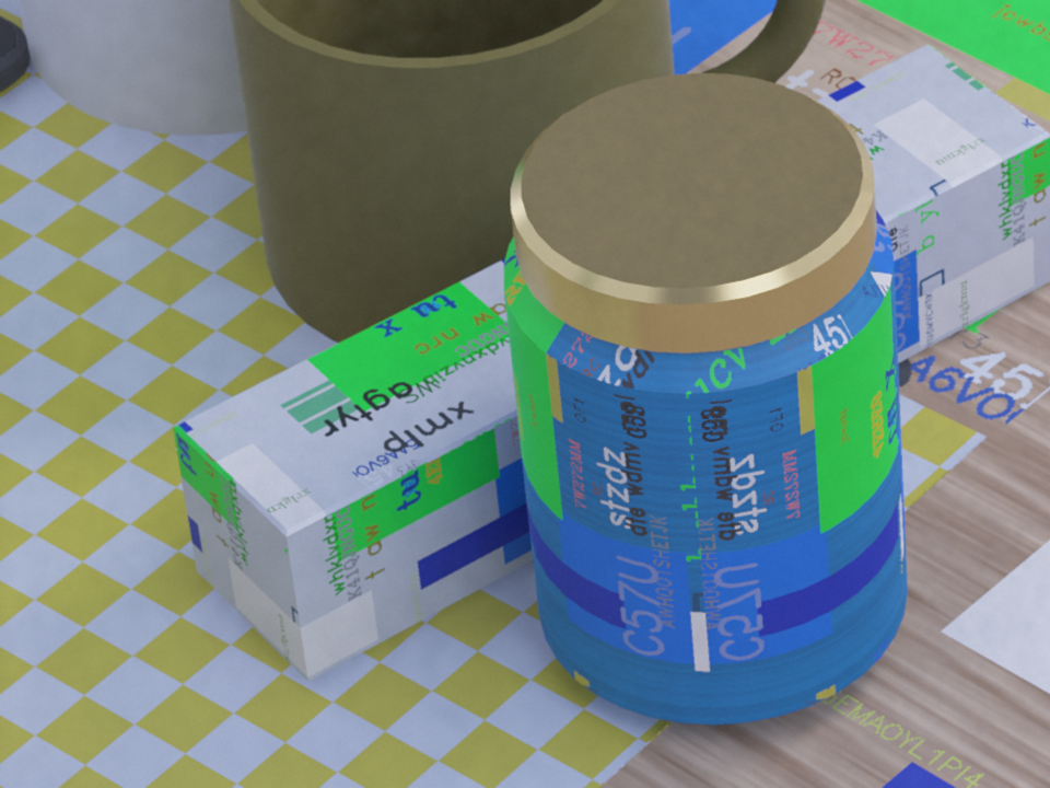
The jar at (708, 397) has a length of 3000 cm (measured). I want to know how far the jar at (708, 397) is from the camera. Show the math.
3000 cm can't be right, so I'll go by the picture.
Actual size ≈ 12.0 cm
Opposite edges: (684, 75), (730, 722)
Size in pixels = √((730 - 684)² + (722 - 75)²) = 649 px
Focal length ≈ 5070 px
Depth = focal length × actual size / size in pixels = 5070 × 12.0 / 649 = 93.7 cm
